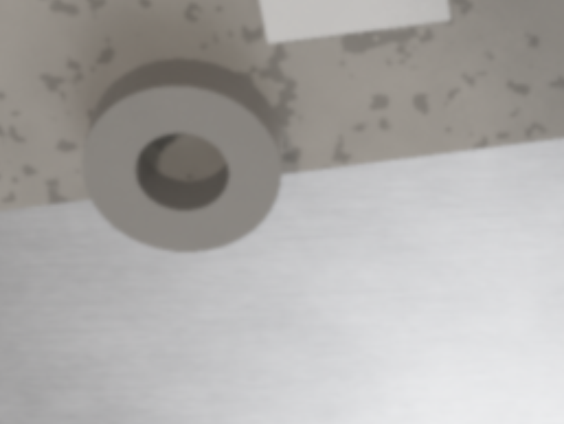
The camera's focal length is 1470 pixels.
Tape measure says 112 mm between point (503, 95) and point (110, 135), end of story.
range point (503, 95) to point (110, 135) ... 112 mm.
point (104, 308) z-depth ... 468 mm.
